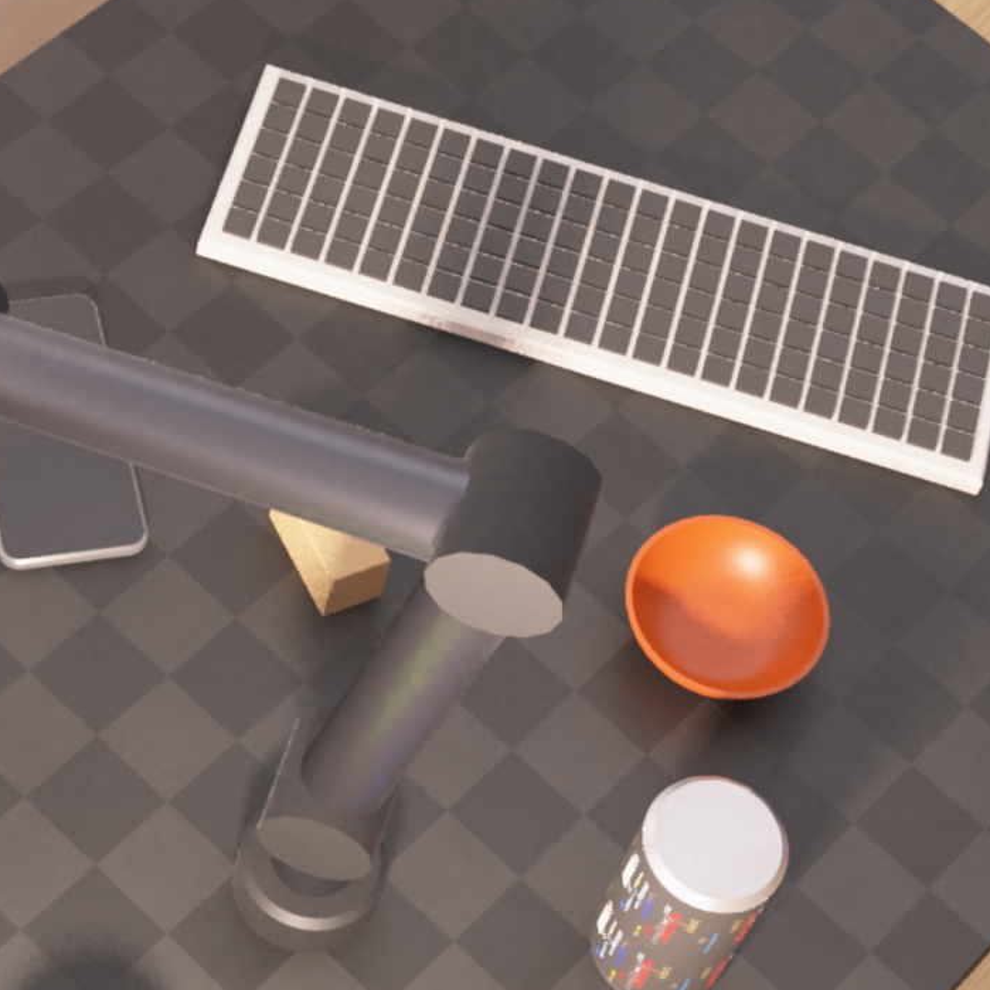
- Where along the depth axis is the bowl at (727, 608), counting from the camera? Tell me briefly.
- Roughly 1.52m from the viewpoint.
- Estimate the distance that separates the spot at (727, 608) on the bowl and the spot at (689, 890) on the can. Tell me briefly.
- 0.25m
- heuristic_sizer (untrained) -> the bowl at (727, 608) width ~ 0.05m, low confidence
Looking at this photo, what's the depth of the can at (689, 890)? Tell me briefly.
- Around 1.3m.
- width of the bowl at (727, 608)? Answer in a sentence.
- My estimate is 0.1m.
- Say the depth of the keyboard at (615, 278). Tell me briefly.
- Roughly 1.6m.
